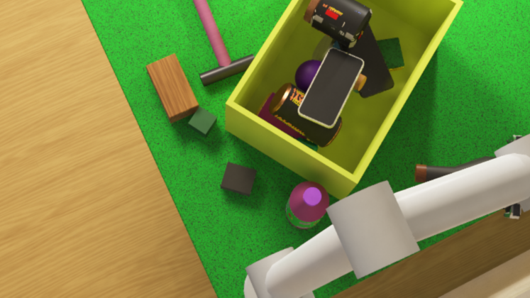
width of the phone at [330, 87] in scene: 0.07 metres
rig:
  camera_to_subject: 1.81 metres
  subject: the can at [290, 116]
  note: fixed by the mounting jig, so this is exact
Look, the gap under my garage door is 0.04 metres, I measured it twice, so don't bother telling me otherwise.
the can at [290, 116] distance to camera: 1.81 metres
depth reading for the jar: 1.81 metres
